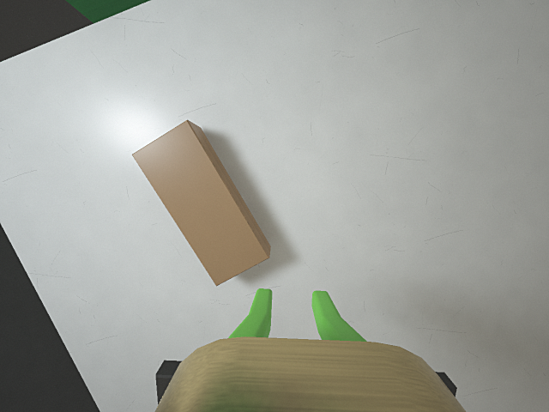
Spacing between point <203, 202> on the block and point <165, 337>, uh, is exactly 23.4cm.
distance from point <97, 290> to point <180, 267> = 13.2cm
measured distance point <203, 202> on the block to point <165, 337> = 23.4cm
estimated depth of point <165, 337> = 32.5cm
